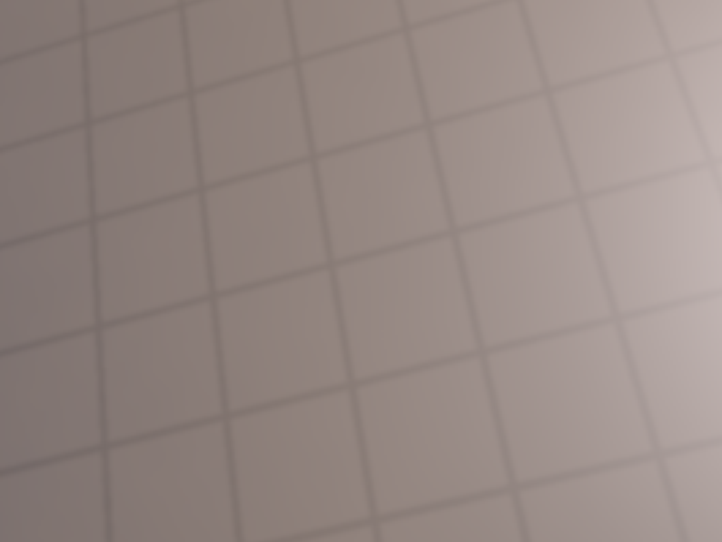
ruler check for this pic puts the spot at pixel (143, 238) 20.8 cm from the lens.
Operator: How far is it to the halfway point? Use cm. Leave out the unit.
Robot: 10.4
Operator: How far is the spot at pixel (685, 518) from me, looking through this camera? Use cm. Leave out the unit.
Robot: 16
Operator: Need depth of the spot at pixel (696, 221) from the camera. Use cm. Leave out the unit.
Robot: 17.8
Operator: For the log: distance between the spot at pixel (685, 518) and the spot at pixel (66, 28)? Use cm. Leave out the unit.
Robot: 17.6
